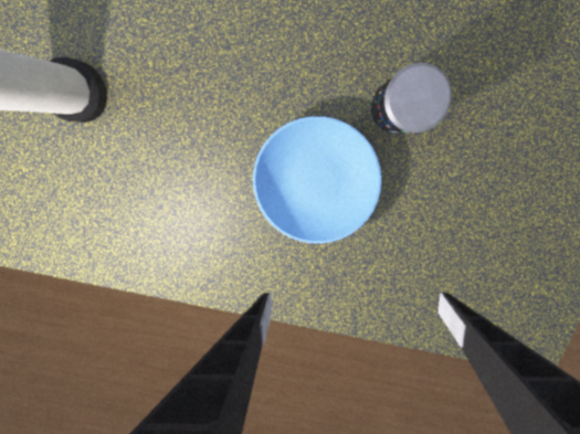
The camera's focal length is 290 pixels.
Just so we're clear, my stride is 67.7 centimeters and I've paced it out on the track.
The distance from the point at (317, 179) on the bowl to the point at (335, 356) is 109.5 centimeters.
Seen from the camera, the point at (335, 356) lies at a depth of 129 centimeters.
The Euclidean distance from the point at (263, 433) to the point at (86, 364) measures 89.6 centimeters.
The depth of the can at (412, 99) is 29.8 centimeters.
